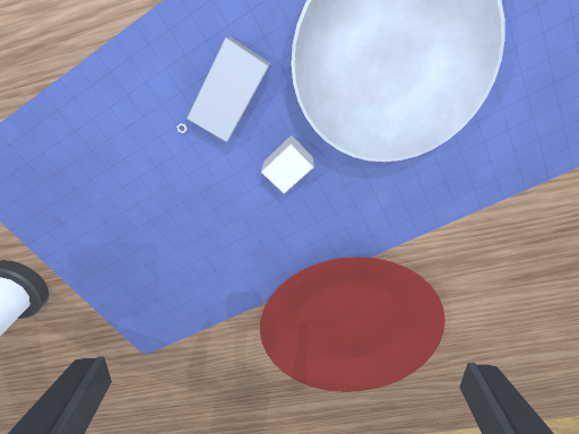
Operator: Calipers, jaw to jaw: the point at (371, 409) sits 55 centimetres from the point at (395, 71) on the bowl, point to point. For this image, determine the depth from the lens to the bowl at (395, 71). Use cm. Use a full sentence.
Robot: The bowl at (395, 71) is at a depth of 35.5 centimetres.
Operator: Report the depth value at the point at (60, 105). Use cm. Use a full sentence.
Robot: Relative to the camera, the point at (60, 105) sits at a depth of 38.3 centimetres.
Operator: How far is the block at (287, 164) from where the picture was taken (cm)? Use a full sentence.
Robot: The distance between the lens and the block at (287, 164) is 36.9 centimetres.
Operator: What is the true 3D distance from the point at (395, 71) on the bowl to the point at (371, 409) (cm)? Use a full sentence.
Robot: The distance from the point at (395, 71) on the bowl to the point at (371, 409) is 55 centimetres.
